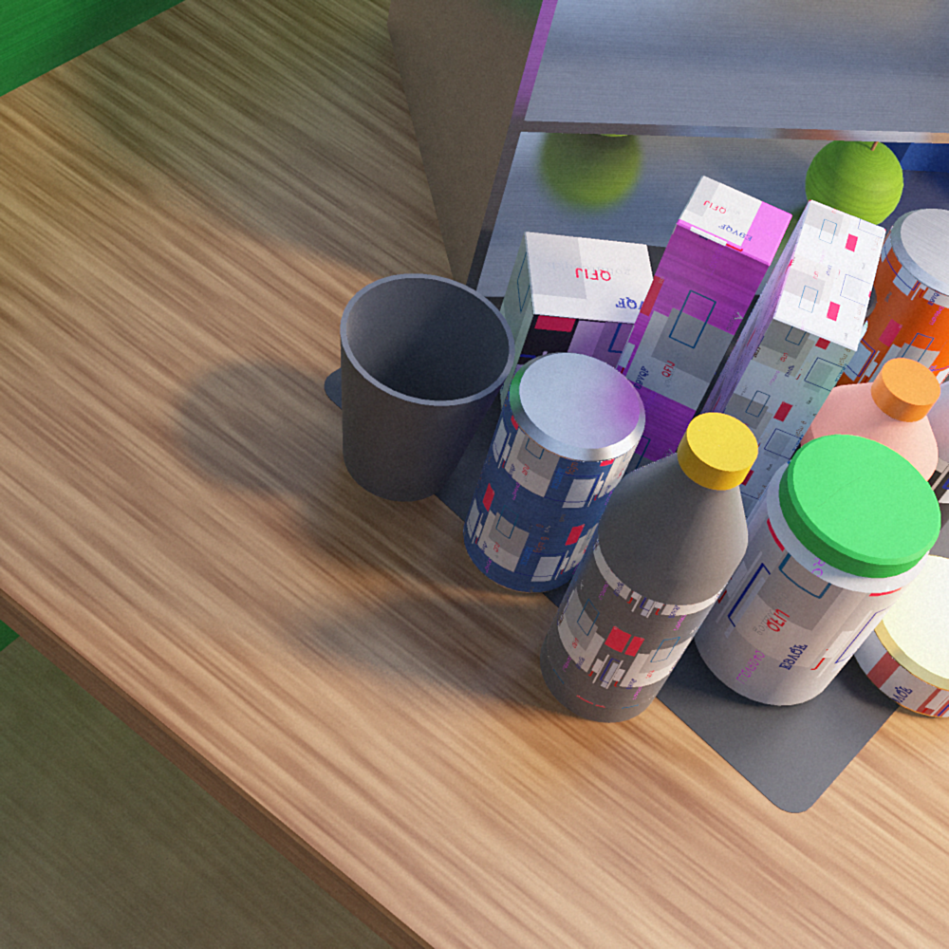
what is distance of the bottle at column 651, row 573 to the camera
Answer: 58.6 centimetres
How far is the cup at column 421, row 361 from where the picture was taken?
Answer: 74.9 centimetres
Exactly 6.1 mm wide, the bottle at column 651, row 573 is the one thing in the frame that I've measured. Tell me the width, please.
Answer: Roughly 6.1 centimetres. The 6.1 mm figure must have the wrong number or unit.
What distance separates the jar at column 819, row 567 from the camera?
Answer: 62.1 centimetres
